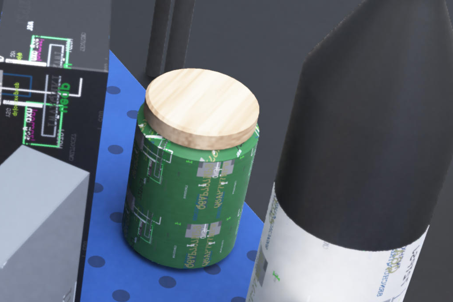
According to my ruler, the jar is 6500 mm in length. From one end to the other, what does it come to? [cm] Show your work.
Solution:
6500 mm can't be right, so I'll go by the picture.
Depth ~ 82.7 cm
Opposite edges: (177, 268), (206, 70)
Span in pixels = sqrt((206 - 177)**2 + (268 - 70)**2) = 200 px
Focal length ~ 1220 px
Real span = depth * span in pixels / focal length = 82.7 * 200 / 1220 = 13.6 cm
